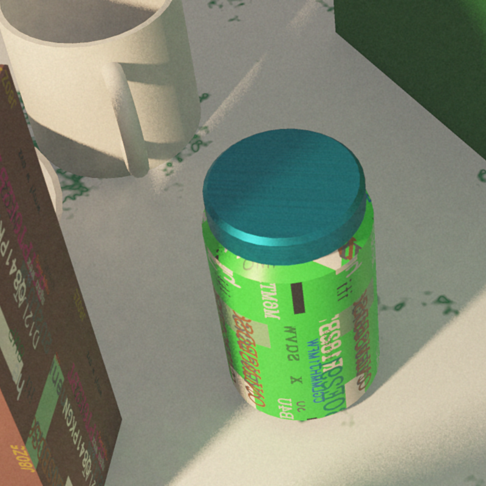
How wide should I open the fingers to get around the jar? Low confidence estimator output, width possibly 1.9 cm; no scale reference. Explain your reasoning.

Depth ≈ 49.2 cm
Opposite edges: (211, 277), (375, 271)
Apparent span = sqrt((375 - 211)^2 + (277 - 271)^2) = 164 px
Focal length ≈ 1260 px
Real span = depth * apparent span / focal length = 49.2 * 164 / 1260 = 6.4 cm
